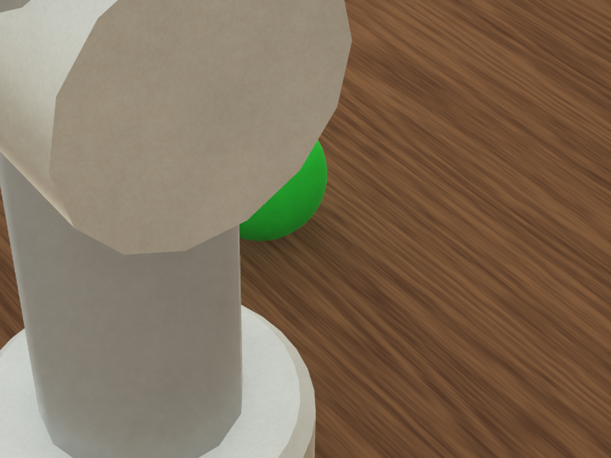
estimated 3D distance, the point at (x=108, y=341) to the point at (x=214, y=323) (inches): 1
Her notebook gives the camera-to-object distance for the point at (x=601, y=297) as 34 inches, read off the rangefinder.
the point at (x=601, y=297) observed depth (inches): 34
